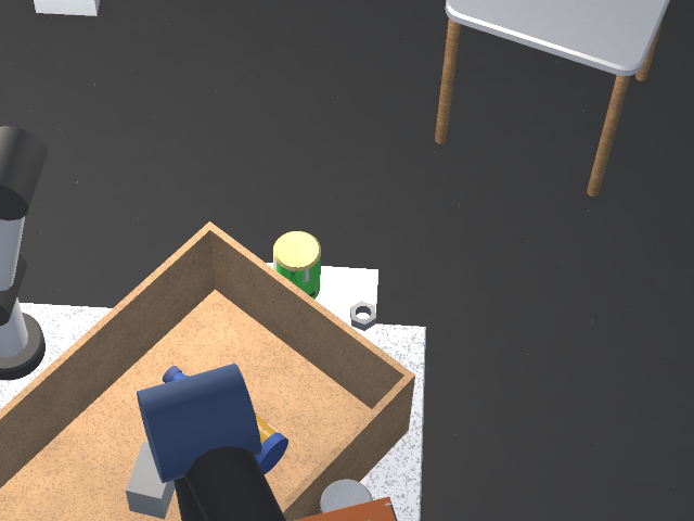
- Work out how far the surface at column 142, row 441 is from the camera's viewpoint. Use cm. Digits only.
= 236
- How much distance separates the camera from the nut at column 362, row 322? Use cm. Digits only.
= 246
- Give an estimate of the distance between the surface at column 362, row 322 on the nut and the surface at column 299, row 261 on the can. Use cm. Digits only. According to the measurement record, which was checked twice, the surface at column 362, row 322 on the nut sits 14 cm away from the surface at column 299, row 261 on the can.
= 14
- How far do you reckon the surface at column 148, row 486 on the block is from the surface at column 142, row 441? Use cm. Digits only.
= 13
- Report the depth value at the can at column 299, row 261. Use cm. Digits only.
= 235
